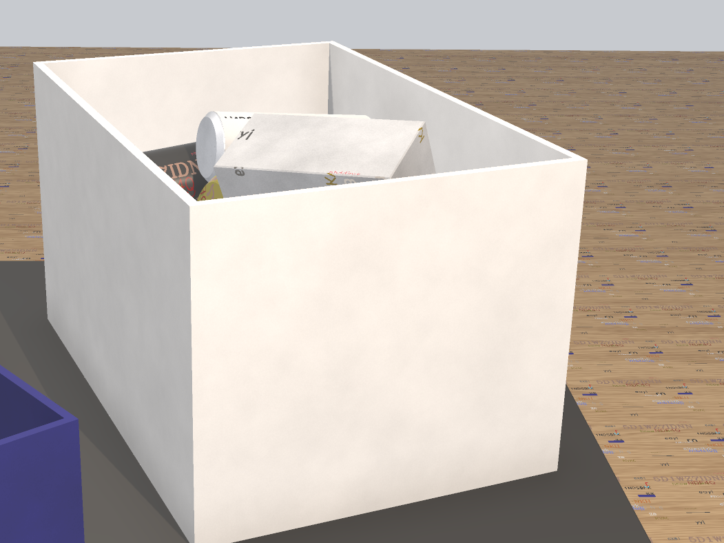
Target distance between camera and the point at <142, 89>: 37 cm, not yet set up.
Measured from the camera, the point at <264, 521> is 82.3 cm away.
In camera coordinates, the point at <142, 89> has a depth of 108.6 cm.
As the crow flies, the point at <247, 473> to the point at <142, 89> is 40.4 cm.
